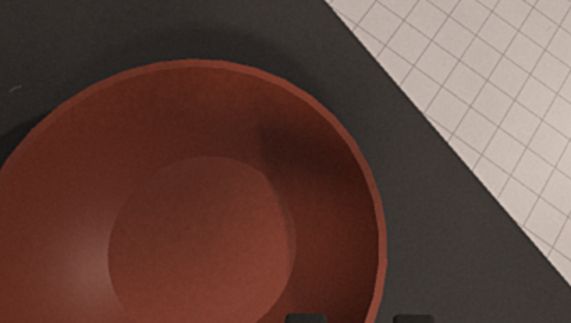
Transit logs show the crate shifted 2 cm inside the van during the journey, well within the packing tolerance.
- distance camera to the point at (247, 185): 22 cm
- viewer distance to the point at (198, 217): 21 cm
